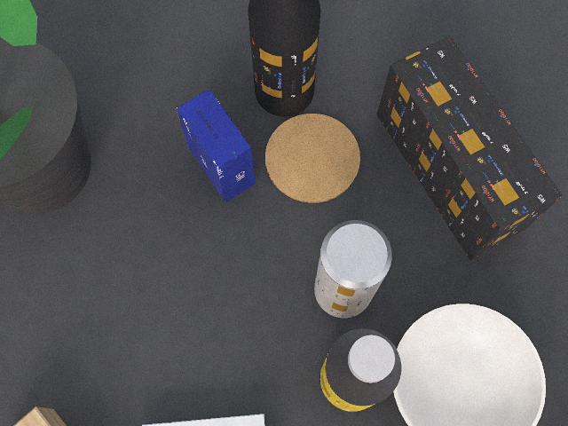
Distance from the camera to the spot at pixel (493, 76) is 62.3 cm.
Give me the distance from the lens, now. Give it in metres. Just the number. 0.623
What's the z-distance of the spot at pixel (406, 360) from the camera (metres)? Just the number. 0.534
